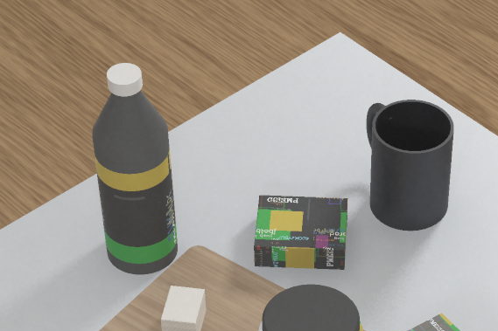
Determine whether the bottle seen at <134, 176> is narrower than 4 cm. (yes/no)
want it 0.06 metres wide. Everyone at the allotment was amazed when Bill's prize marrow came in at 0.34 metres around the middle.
No.
